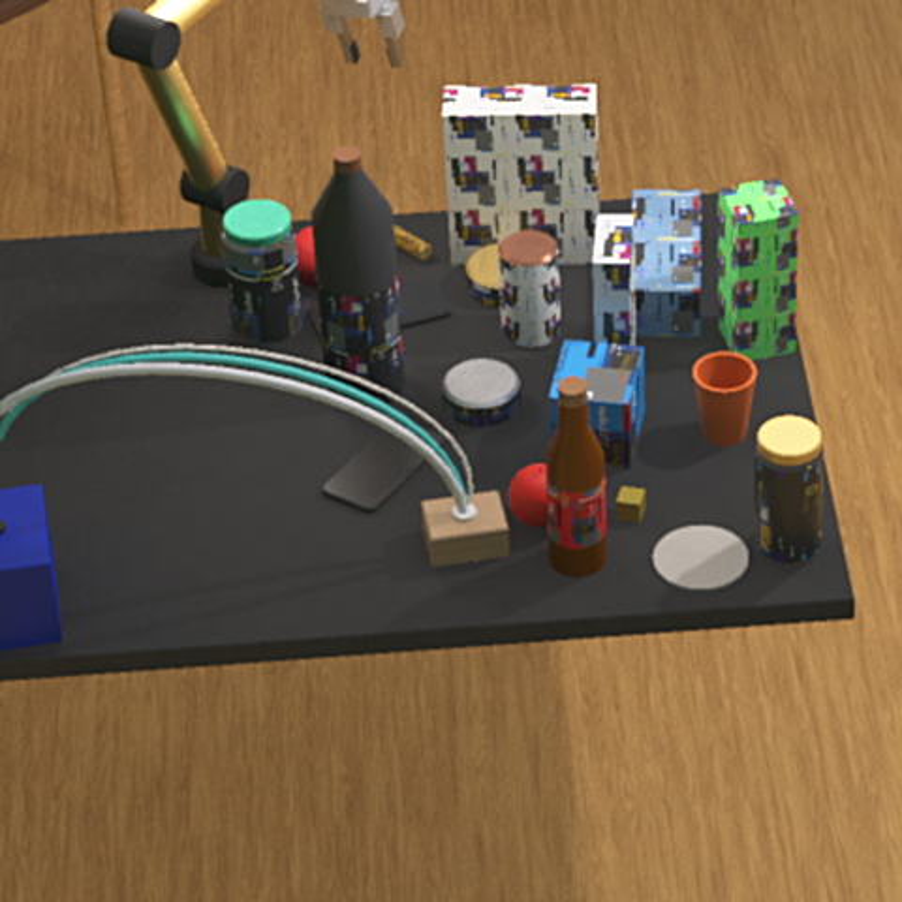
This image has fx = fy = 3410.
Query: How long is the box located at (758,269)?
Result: about 0.2 metres
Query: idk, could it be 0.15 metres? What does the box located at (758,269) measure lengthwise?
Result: about 0.2 metres
